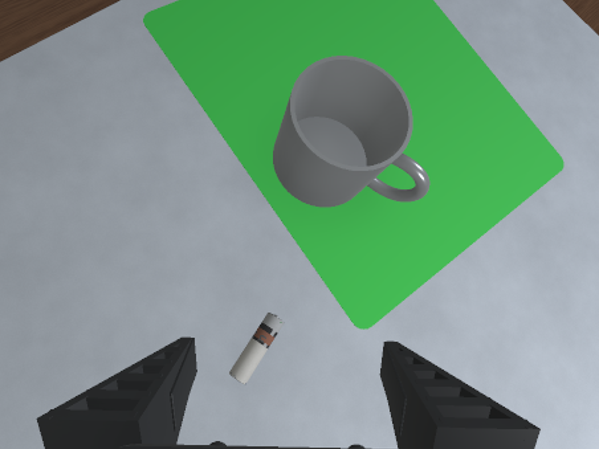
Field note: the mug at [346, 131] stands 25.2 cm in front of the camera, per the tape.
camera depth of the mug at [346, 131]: 25.2 cm
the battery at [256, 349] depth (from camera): 19.8 cm
